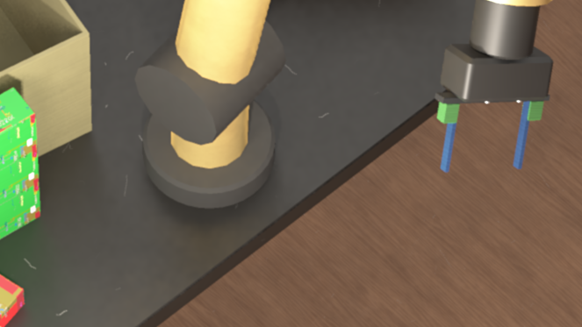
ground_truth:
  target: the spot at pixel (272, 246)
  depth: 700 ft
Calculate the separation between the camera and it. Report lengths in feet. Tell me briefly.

700 ft can't be right. It looks like about 14.7 ft.

